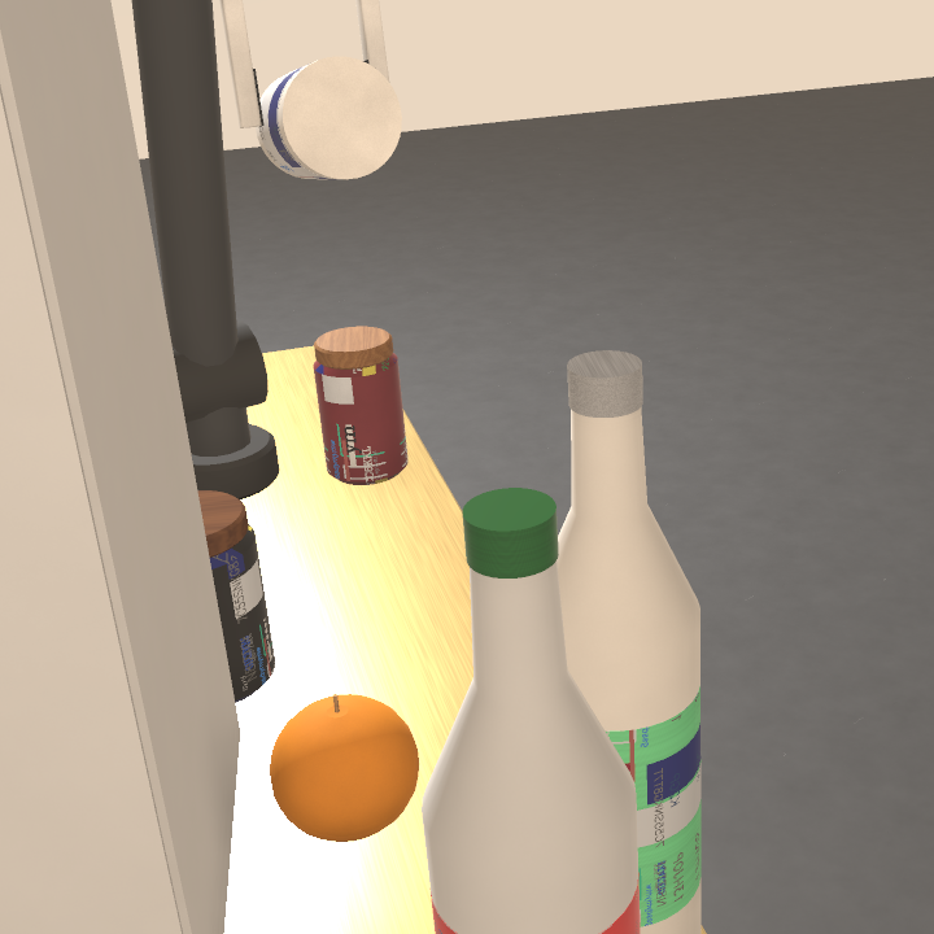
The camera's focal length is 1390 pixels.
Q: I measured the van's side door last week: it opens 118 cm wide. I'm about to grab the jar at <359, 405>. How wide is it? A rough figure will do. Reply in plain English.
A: I'd put it at 7 cm.
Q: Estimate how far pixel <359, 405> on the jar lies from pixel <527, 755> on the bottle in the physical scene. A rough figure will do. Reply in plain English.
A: It comes to 69 cm.
